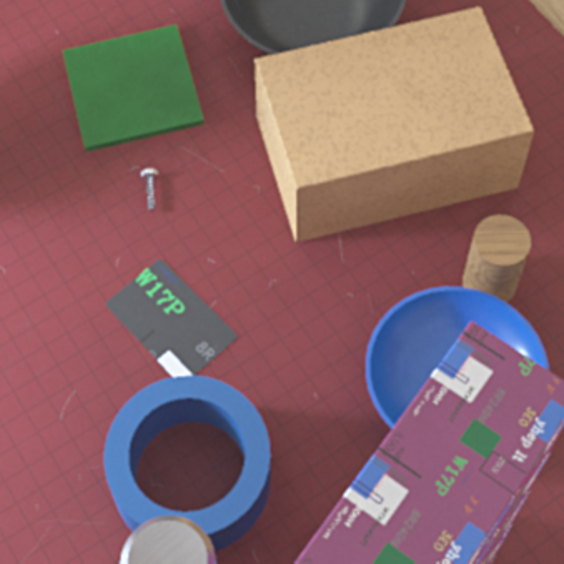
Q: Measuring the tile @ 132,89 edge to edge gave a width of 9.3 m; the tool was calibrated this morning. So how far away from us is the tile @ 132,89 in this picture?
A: 106.1 cm.
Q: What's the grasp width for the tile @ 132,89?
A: I think there's been a mix-up: it looks like 9.3 cm, not 9.3 m.
